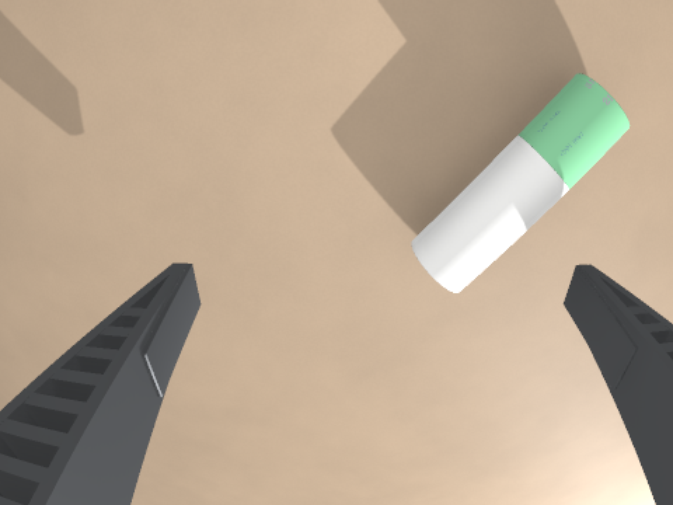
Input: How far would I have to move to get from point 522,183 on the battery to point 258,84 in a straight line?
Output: Roughly 2.9 inches
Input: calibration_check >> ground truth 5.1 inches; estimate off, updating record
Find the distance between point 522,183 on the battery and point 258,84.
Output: 5.1 inches
